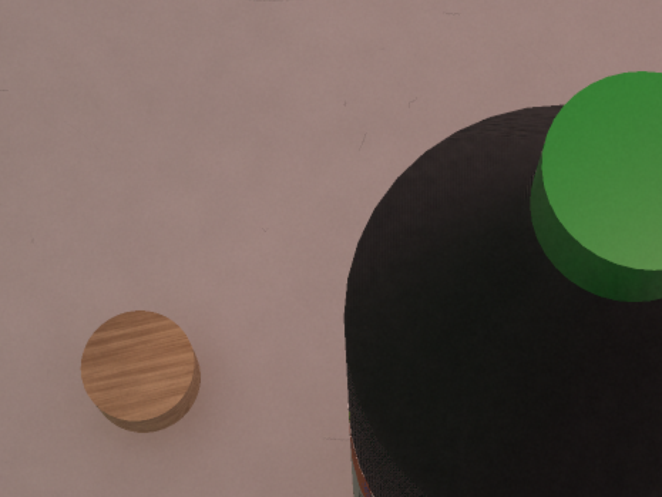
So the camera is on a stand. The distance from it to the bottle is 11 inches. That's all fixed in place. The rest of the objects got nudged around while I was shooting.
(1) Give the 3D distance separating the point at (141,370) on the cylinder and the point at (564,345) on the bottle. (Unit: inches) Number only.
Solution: 13.3
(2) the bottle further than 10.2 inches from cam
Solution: yes
